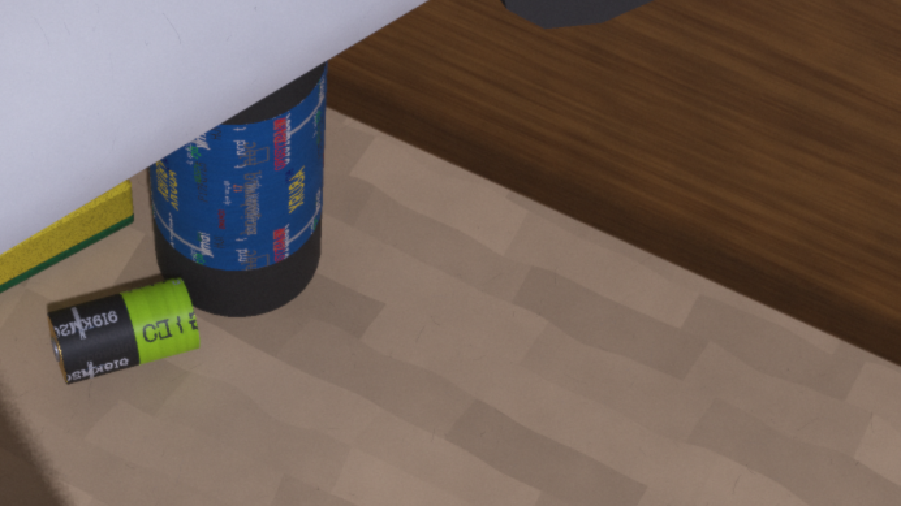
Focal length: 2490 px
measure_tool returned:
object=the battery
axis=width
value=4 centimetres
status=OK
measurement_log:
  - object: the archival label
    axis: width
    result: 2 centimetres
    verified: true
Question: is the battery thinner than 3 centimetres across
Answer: no

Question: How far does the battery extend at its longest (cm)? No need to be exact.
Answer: 8 centimetres

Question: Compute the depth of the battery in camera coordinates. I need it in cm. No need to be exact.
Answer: 134 centimetres

